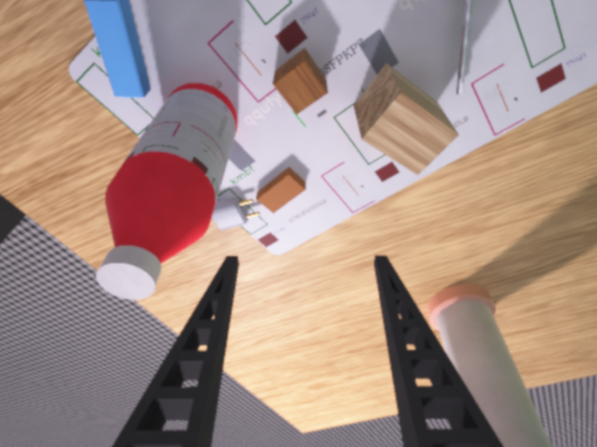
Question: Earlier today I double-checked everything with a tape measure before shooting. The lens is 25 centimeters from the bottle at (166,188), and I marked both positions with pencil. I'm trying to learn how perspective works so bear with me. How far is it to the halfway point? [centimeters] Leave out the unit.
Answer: 12.5

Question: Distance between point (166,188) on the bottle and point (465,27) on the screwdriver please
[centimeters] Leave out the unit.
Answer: 28.1

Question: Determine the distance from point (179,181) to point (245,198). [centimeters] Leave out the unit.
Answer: 20.5

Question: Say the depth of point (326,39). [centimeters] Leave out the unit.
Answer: 34.1

